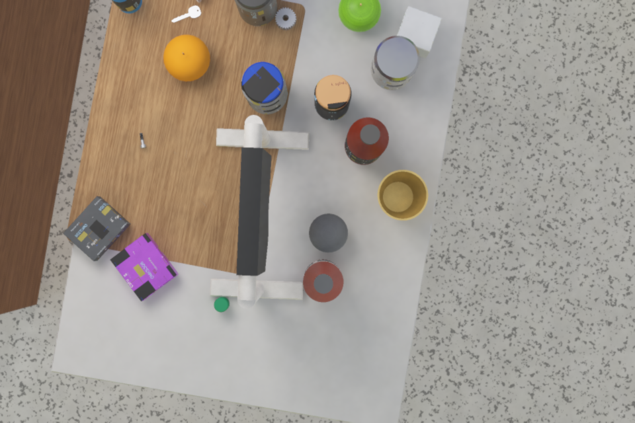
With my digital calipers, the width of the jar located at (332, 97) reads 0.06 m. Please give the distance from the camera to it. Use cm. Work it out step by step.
Physical size = 6.0 cm (from the question)
Endpoints: (314, 97), (350, 97)
Apparent size = 350 - 314 = 36 px
Focal length: about 920 px
Distance = focal length * physical size / apparent size = 920 * 6.0 / 36 = 153.3 cm
